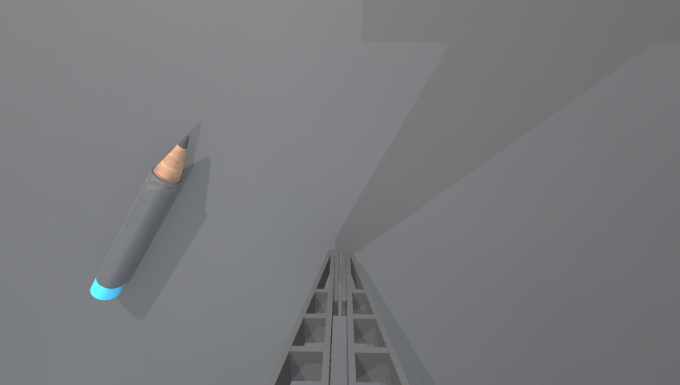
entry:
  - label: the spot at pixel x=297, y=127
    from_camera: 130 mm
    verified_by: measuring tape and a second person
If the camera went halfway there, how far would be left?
65 mm
